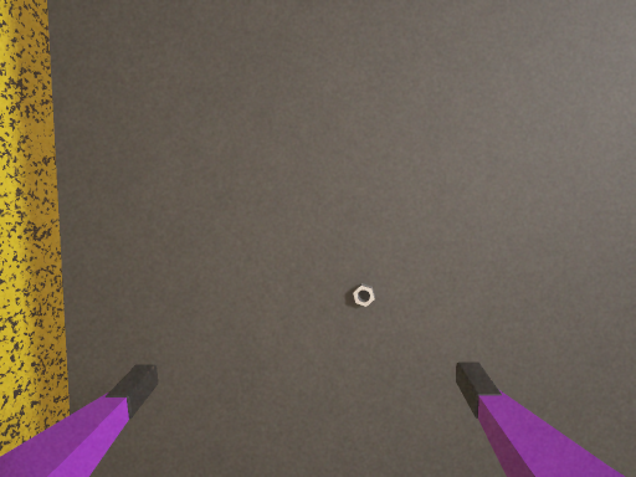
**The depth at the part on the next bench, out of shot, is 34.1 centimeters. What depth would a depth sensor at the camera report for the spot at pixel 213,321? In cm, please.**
38

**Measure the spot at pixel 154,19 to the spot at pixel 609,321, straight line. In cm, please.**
44.8

